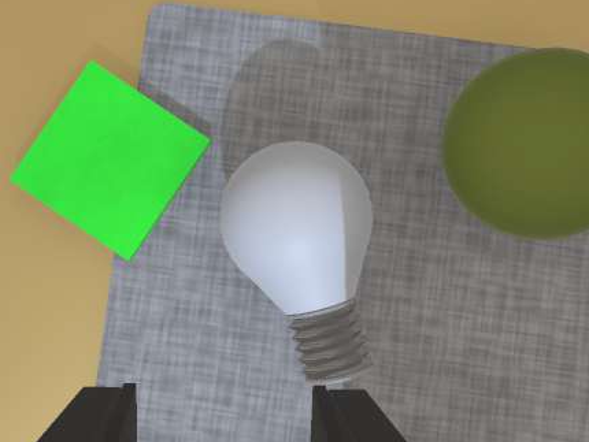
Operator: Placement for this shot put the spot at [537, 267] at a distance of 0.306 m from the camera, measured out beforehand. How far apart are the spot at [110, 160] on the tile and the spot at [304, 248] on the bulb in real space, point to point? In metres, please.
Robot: 0.111 m
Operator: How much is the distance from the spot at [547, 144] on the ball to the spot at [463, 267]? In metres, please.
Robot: Straight line: 0.091 m.
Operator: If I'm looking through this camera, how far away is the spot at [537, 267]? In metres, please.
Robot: It's 0.306 m.
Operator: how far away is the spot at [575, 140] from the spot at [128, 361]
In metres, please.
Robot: 0.214 m
